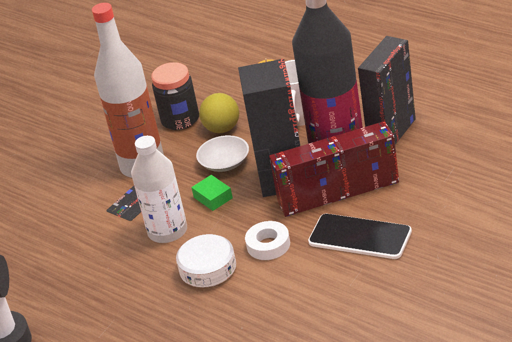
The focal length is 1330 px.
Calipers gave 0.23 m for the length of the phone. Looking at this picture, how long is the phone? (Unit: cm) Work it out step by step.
Real size: about 23.0 cm (given)
No estimate is needed, so the answer is 23.0 cm.
